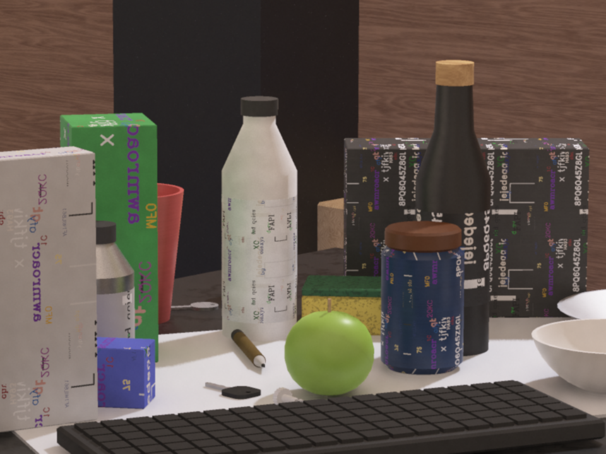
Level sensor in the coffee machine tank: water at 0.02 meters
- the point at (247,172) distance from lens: 2.16 meters.
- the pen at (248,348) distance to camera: 2.11 meters.
